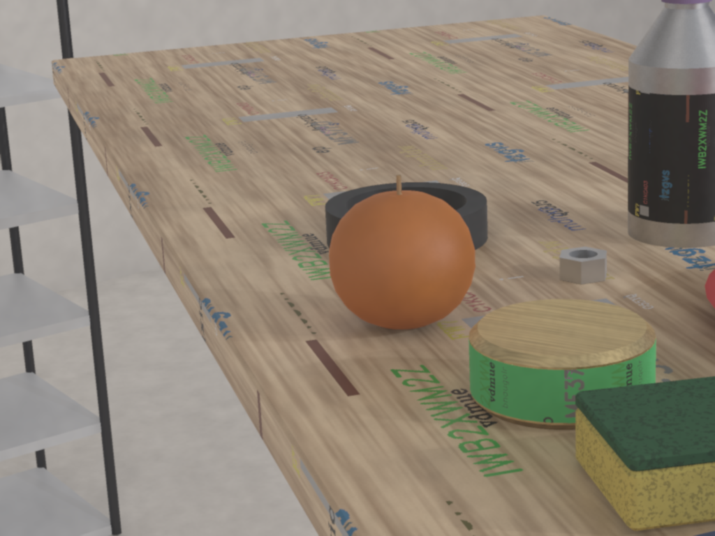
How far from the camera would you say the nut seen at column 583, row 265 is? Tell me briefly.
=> About 88.2 cm from the camera.
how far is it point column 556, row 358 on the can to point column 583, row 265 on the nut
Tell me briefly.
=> About 20.8 cm.
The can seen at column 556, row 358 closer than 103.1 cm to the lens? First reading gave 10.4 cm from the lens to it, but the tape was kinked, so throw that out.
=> yep
